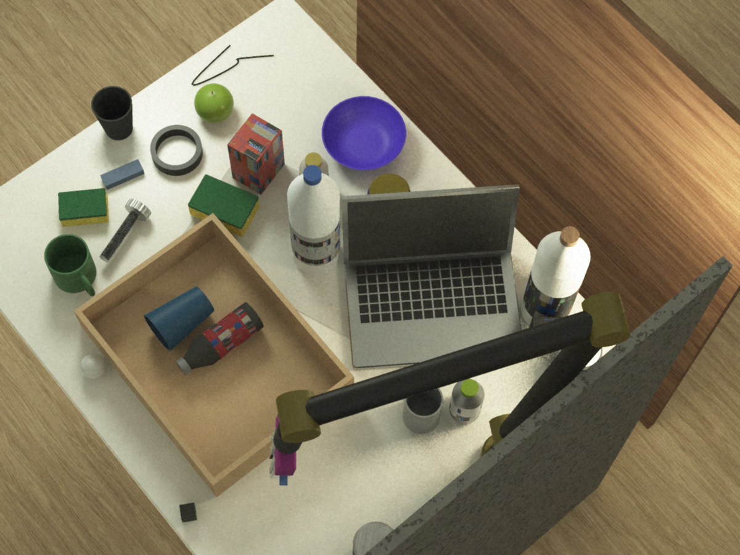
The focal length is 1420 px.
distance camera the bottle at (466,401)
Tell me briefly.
It's roughly 2.38 m from the lens.
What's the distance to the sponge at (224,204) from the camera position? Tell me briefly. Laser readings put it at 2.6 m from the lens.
It's 2.6 m away.
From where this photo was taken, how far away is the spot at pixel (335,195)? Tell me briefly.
Depth: 2.38 m.
